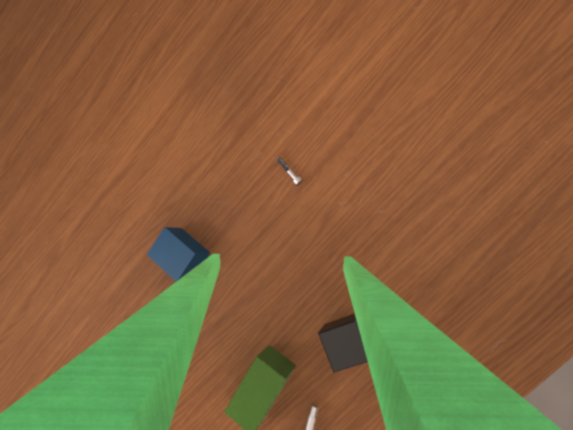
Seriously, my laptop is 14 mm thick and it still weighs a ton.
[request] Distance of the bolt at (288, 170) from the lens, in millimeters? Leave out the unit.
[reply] 369
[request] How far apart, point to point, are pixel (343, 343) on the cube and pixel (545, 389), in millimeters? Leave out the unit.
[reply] 927
